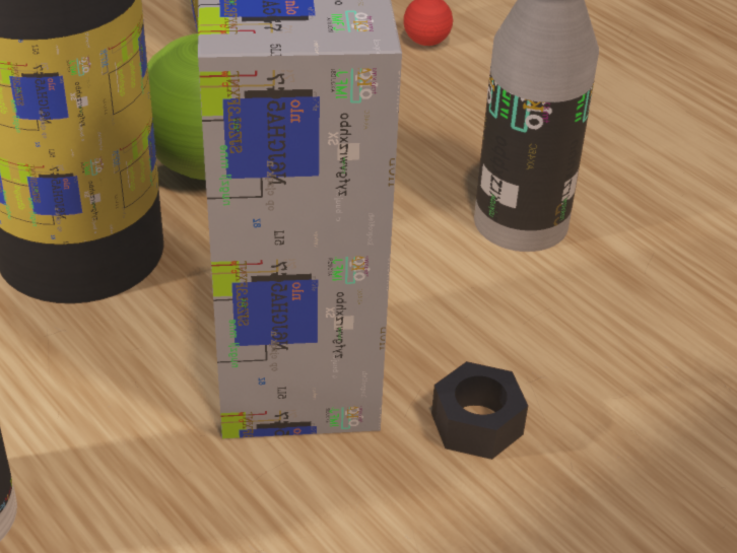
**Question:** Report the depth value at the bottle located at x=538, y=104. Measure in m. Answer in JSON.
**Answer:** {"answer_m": 0.643}

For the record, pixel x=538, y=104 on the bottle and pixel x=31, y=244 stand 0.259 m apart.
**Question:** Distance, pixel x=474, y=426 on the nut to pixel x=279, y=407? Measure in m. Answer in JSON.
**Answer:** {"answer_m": 0.088}

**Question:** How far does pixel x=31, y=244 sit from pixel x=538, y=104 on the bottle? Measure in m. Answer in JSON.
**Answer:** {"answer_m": 0.259}

